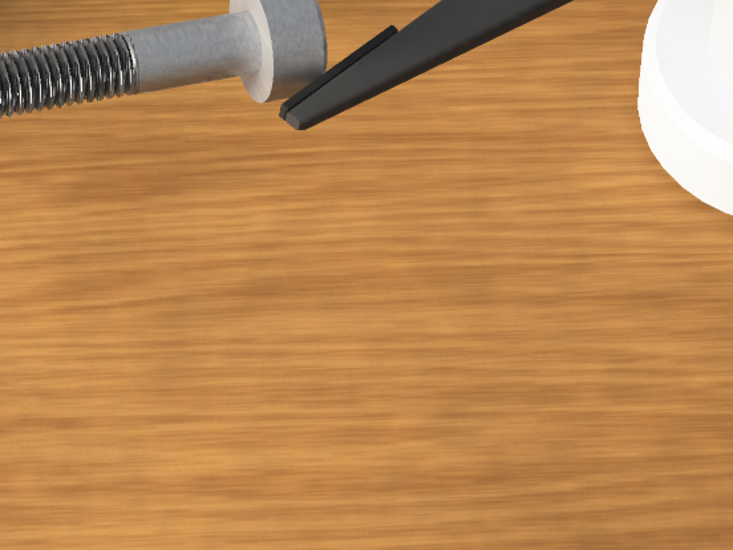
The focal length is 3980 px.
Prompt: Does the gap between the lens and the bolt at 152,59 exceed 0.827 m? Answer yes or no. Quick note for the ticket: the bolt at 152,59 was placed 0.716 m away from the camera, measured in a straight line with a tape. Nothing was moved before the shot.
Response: no

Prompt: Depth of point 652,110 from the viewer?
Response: 1.017 m

